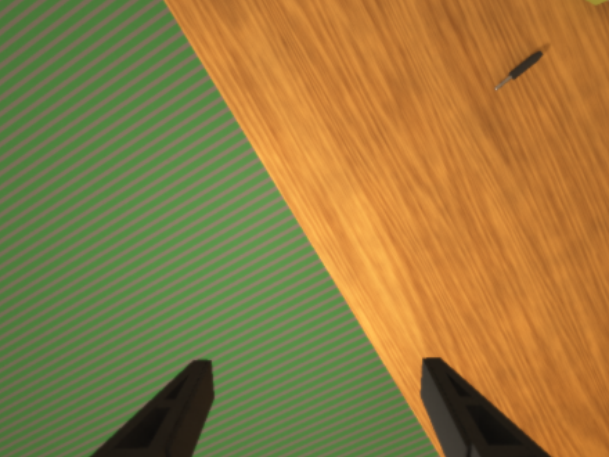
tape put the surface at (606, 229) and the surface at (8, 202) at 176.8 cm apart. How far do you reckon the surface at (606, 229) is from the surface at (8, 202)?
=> 176.8 cm
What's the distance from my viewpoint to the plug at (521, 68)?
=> 44.2 cm
